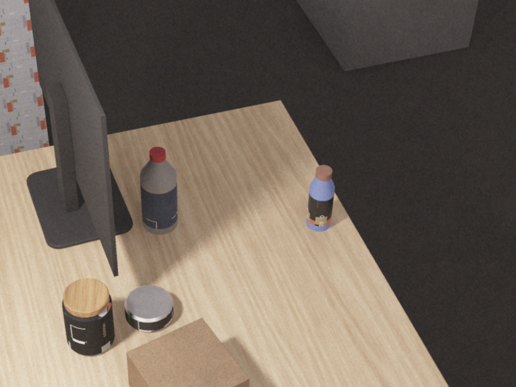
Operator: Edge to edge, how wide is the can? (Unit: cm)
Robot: approx. 8 centimetres
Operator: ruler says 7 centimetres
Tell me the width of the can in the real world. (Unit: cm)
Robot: 7 centimetres
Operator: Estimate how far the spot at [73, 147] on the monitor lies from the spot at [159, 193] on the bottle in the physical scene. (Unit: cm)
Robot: approx. 15 centimetres
